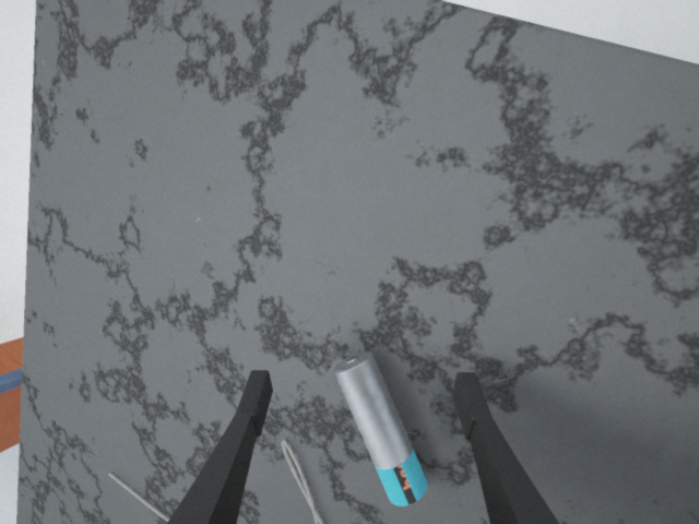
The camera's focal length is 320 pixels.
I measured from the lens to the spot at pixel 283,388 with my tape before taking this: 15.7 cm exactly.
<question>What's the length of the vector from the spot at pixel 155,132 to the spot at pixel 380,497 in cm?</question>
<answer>20.3 cm.</answer>
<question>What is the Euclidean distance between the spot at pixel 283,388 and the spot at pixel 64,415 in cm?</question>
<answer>21.8 cm.</answer>
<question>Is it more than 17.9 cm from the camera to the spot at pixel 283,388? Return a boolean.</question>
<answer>False</answer>
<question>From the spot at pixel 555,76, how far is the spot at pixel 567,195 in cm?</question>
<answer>3.4 cm.</answer>
